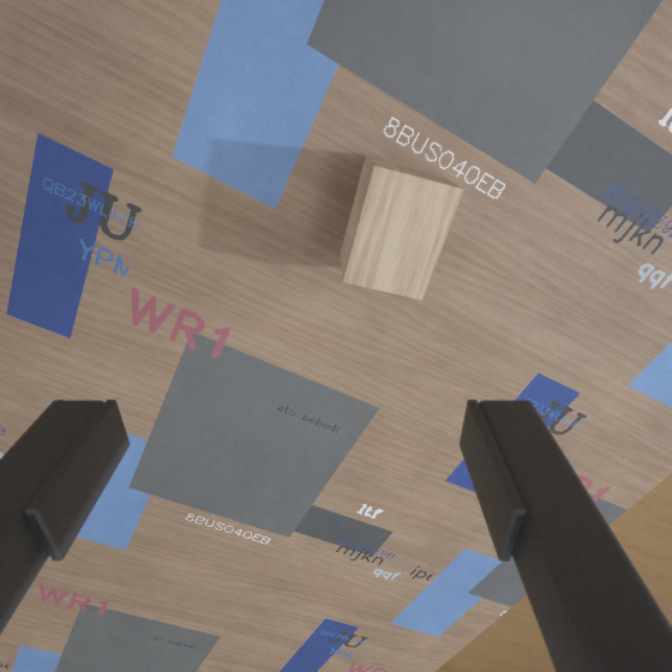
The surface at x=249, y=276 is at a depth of 19.2 centimeters.
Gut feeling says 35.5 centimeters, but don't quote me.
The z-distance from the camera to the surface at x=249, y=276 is 19.2 centimeters.
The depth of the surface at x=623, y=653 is 5.2 centimeters.
